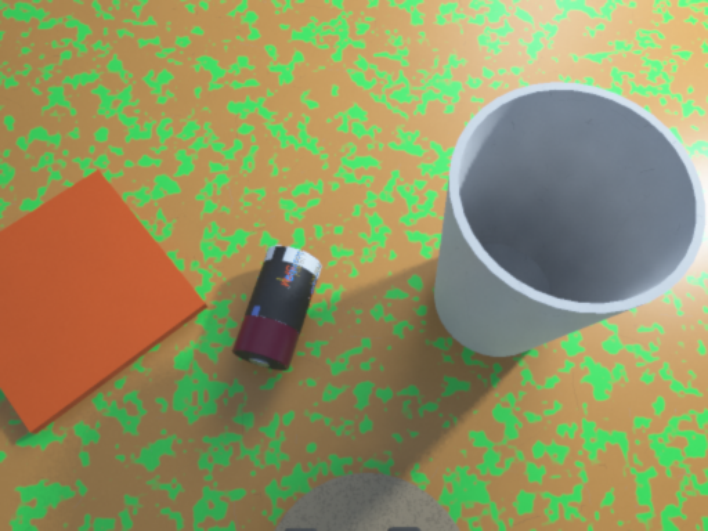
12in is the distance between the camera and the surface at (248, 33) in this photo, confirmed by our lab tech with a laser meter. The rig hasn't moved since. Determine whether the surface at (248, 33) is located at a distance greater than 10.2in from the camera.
Yes
